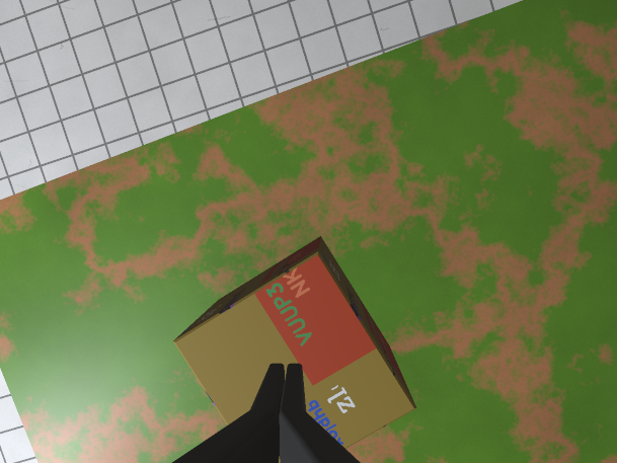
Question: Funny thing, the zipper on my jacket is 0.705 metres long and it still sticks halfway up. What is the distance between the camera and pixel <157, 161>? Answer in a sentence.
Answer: The camera is 0.216 metres from pixel <157, 161>.

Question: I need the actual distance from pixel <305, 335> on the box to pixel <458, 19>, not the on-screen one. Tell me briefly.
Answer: approx 0.17 metres

